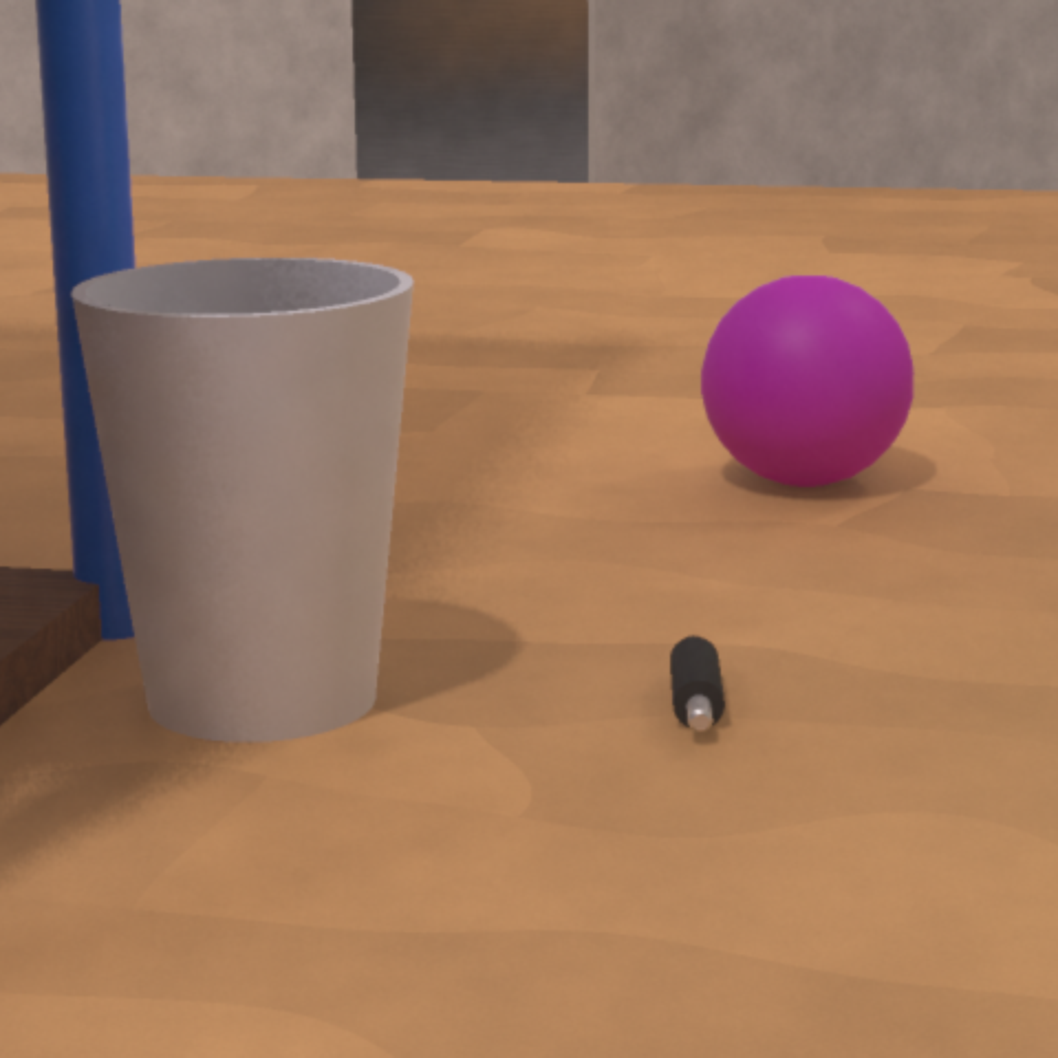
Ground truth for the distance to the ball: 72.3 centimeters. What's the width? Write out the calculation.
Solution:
Distance = 72.3 cm (from the question)
Edges: (732, 455), (882, 305)
Size in pixels = sqrt((882 - 732)**2 + (455 - 305)**2) = 212 px
Focal length ~ 2340 px
Real size = distance * size in pixels / focal length = 72.3 * 212 / 2340 = 6.6 cm
